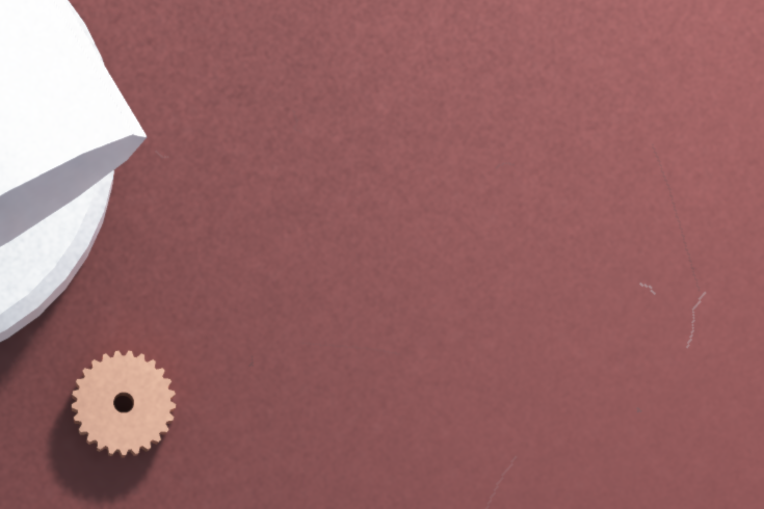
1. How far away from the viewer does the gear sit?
83.7 cm
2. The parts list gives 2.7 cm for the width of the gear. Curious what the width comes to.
2.7 cm
